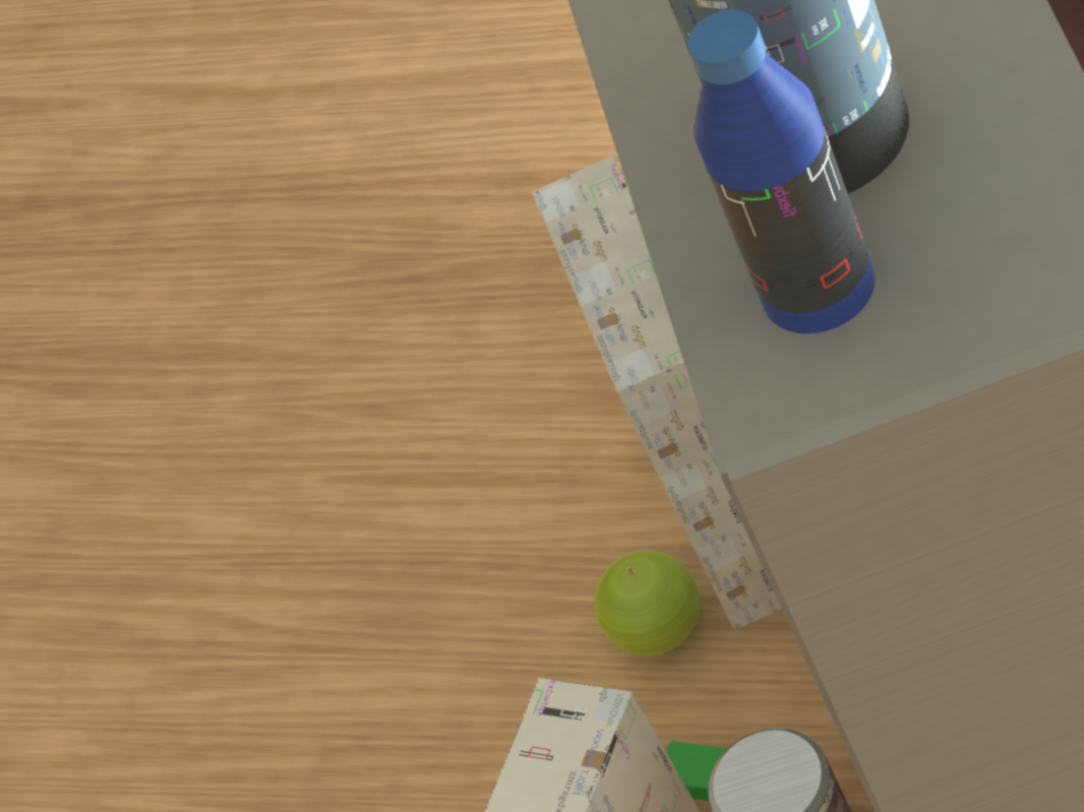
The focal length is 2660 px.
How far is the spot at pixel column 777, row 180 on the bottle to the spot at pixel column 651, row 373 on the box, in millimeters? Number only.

462

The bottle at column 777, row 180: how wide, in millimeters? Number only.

52

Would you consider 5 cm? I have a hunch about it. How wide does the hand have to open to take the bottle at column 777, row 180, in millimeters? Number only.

52

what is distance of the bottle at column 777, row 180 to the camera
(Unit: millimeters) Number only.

1130

